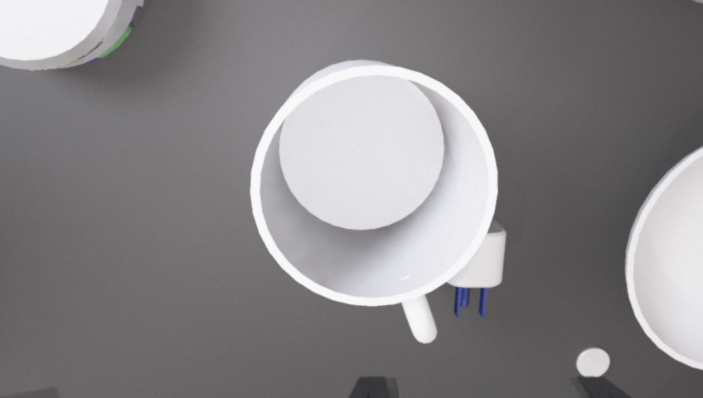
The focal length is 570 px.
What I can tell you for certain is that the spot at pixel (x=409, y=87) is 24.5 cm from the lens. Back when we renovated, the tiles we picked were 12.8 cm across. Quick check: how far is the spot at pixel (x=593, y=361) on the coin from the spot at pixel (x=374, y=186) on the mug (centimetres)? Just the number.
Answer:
14.3
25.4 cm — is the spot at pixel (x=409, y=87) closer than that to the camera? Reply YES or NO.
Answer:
YES
